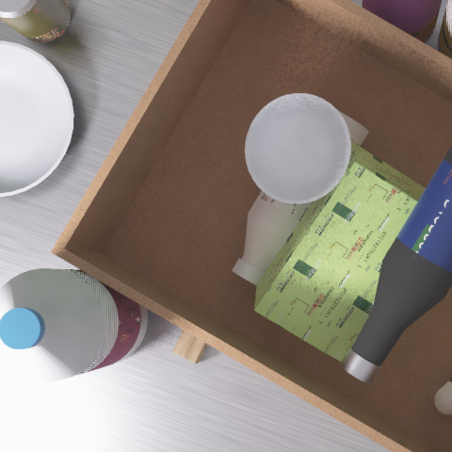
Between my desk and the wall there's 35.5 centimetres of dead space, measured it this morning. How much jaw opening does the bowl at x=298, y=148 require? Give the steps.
Depth ≈ 124.1 cm
Opposite edges: (245, 148), (350, 148)
Span in pixels = 350 - 245 = 105 px
Focal length ≈ 1460 px
Actual span = depth * span in pixels / focal length = 124.1 * 105 / 1460 = 8.9 cm
